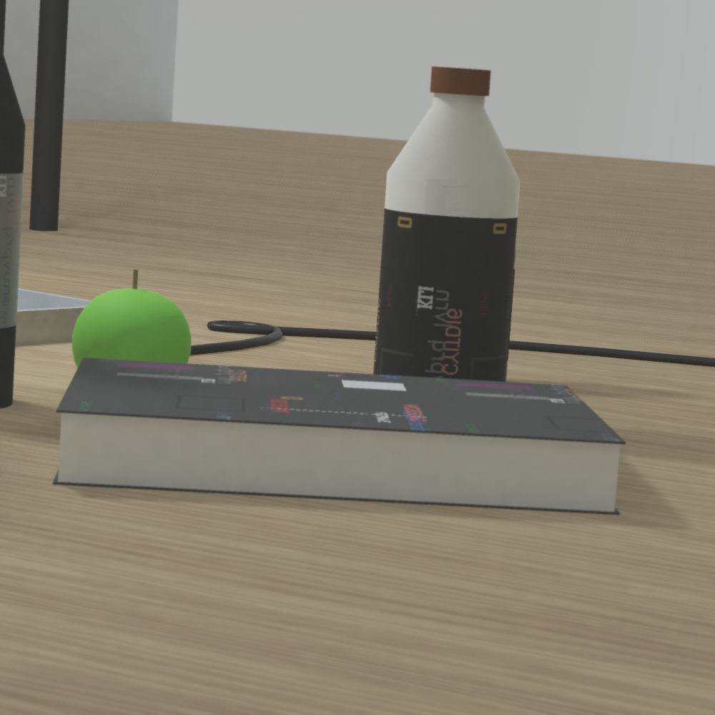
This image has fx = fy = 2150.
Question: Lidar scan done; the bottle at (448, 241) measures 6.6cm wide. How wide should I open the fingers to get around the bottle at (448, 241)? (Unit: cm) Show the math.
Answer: True span ≈ 6.6 cm (your figure)
Answer: 6.6 cm
